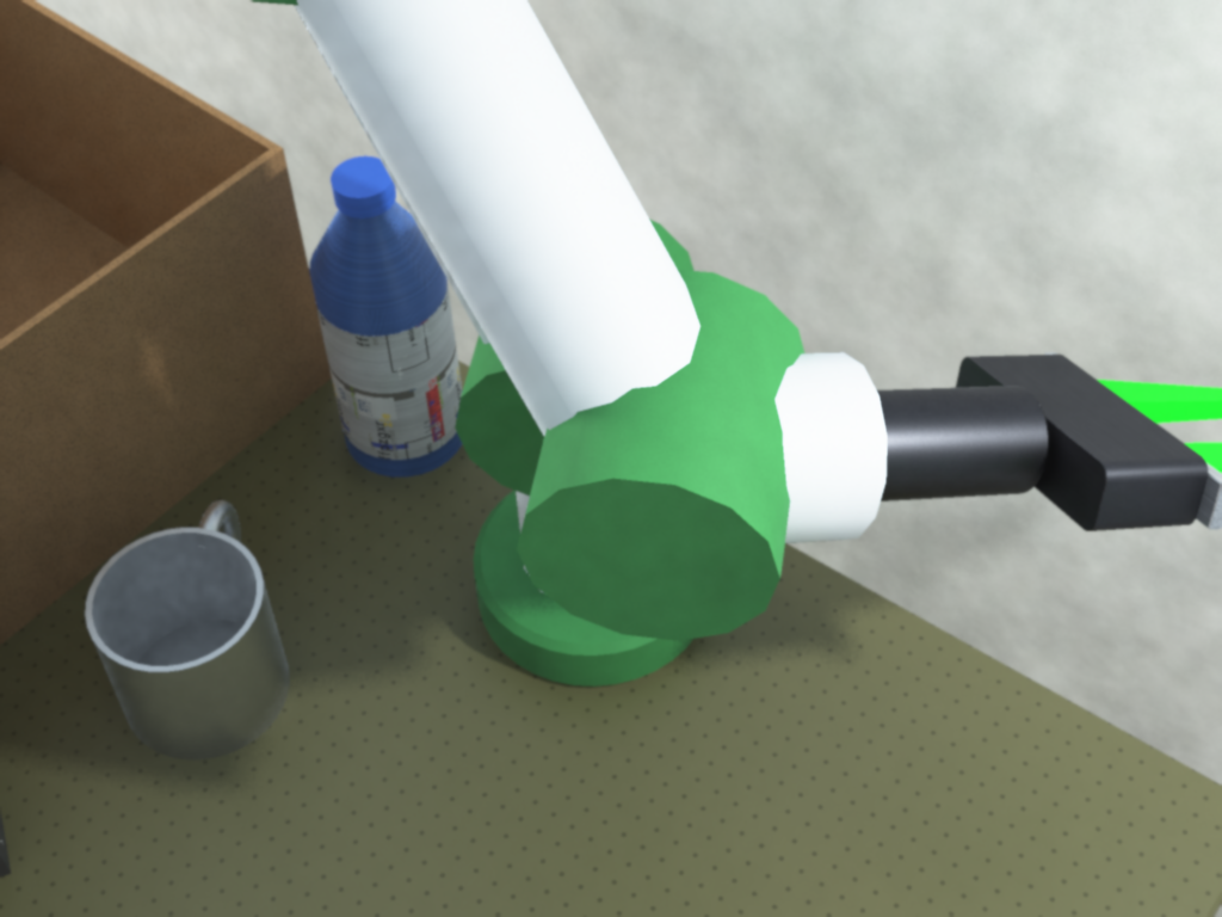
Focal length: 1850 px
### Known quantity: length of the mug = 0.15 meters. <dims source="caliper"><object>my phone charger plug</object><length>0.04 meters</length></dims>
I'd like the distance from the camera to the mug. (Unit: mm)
1273

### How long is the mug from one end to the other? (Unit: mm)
150

